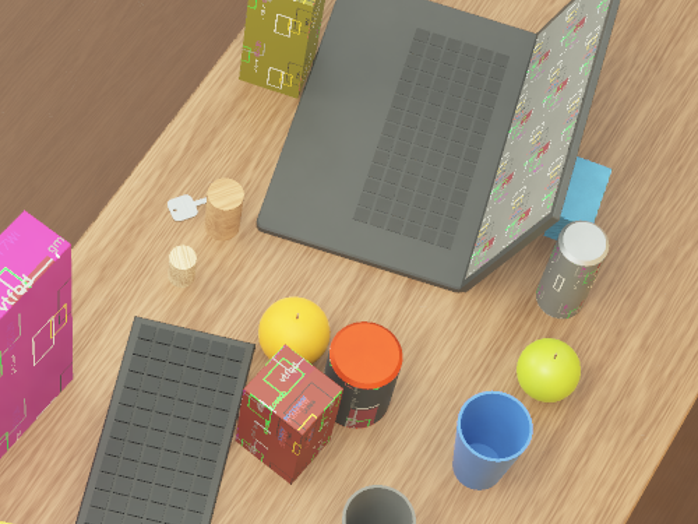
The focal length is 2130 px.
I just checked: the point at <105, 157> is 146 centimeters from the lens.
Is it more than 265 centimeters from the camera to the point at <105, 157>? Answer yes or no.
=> no
